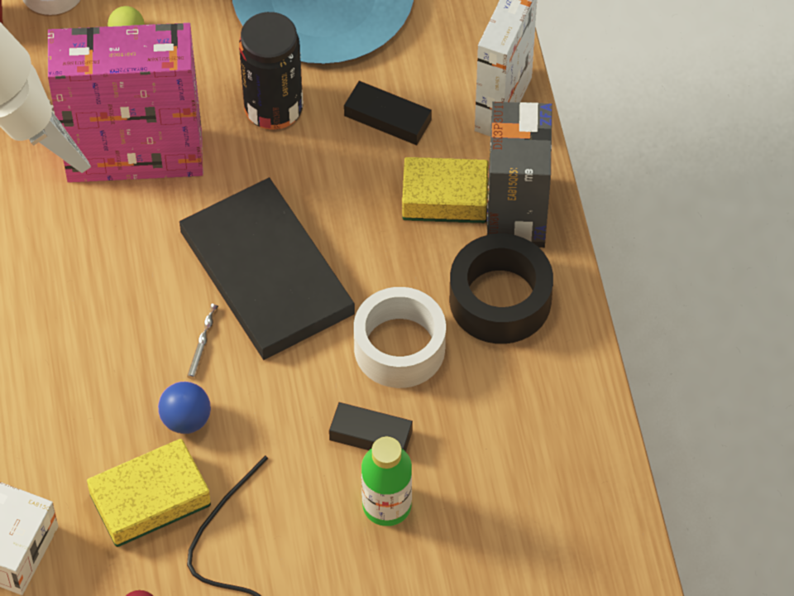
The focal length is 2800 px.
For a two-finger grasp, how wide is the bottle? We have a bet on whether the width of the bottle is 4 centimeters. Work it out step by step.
Distance ≈ 291.6 cm
Endpoints: (361, 481), (411, 481)
Span in pixels = 411 - 361 = 50 px
Physical span = distance × span in pixels / focal length = 291.6 × 50 / 2800 = 5.2 cm
